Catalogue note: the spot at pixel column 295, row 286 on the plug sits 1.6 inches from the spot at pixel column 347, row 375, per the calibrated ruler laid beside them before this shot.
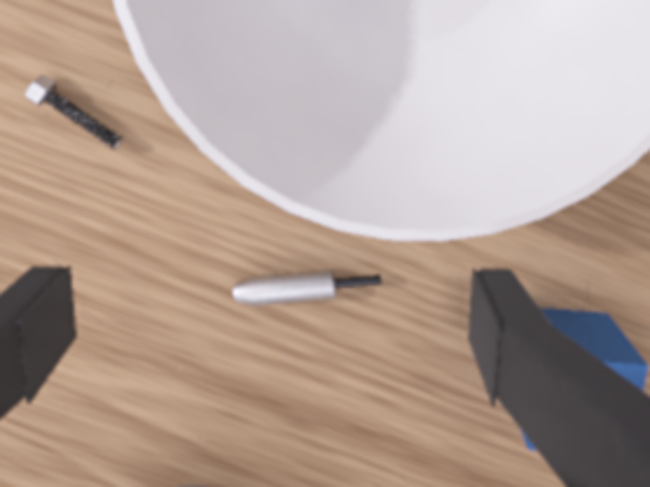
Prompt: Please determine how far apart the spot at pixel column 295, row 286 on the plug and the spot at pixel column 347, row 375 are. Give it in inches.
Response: 1.6 inches

